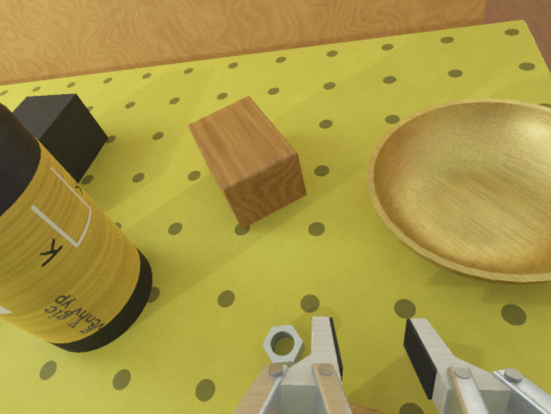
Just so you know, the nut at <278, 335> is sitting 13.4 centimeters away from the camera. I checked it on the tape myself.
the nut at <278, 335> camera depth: 13.4 centimeters.
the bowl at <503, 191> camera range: 15.2 centimeters.
